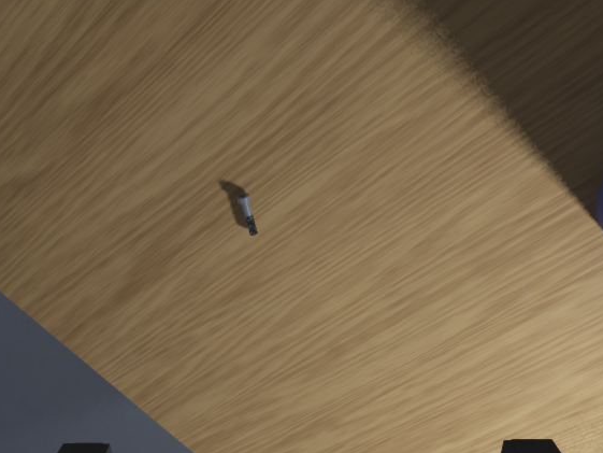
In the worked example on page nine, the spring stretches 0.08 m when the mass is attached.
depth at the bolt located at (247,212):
0.32 m
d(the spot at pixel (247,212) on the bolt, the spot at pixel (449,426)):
0.26 m
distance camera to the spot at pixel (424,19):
0.27 m
